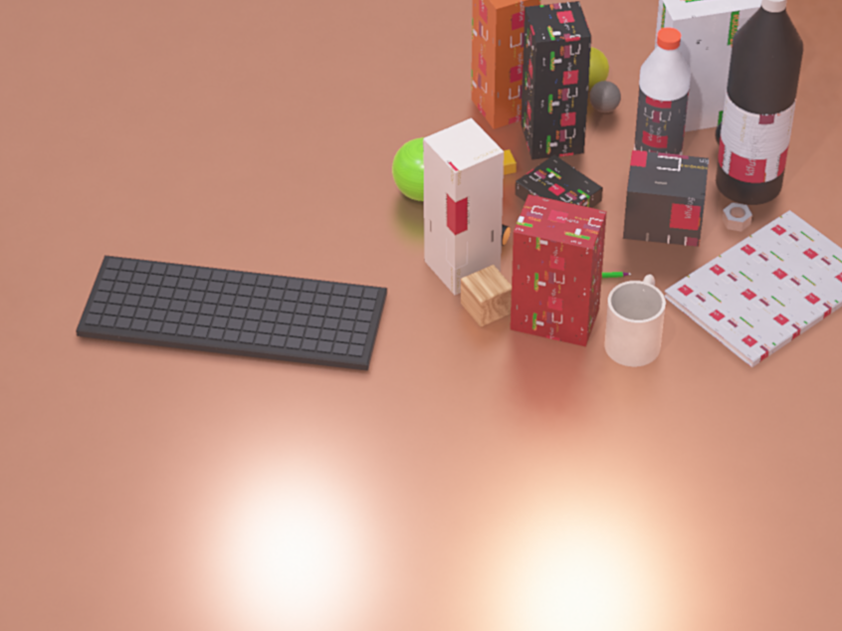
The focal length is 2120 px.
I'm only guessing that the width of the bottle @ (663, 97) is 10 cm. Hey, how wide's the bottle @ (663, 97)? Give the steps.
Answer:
Distance: about 271.0 cm
Edges: (639, 87), (688, 92)
Apparent size = sqrt((688 - 639)^2 + (92 - 87)^2) = 49 px
True size = distance * apparent size / focal length = 271.0 * 49 / 2120 = 6.3 cm
